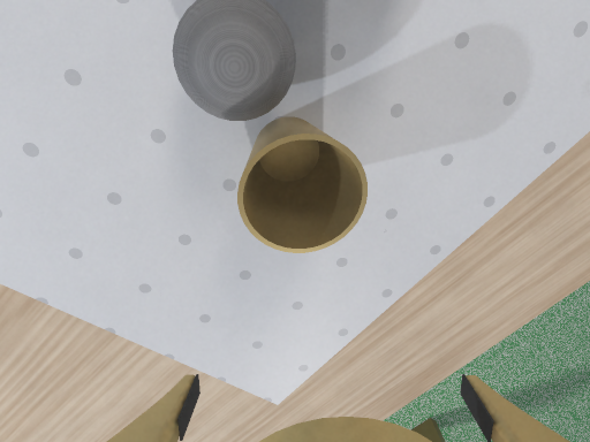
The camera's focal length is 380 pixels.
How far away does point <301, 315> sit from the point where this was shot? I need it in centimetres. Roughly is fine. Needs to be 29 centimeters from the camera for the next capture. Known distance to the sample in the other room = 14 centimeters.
35

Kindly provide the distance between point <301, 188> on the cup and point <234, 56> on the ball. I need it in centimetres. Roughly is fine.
11

